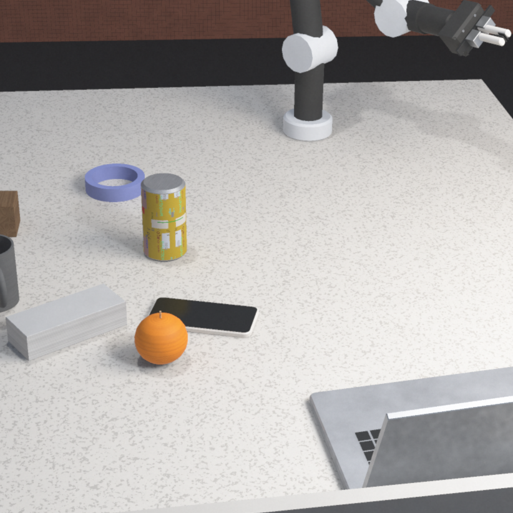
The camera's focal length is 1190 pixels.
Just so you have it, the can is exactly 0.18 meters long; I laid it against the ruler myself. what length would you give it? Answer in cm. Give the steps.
Physical size ≈ 18.0 cm (from the question)
No estimate is needed, so the answer is 18.0 cm.
